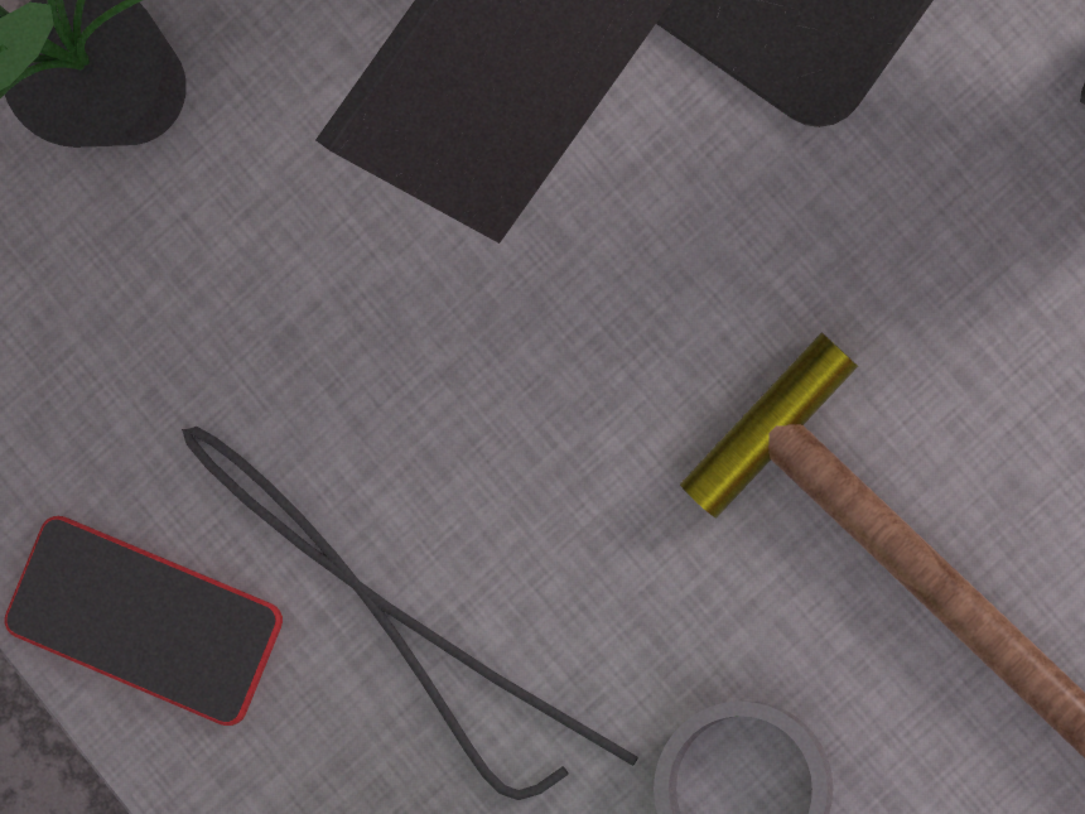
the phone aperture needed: 0.07 metres.
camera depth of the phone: 1.91 metres.
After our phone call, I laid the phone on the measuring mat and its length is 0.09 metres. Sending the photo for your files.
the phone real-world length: 0.09 metres.
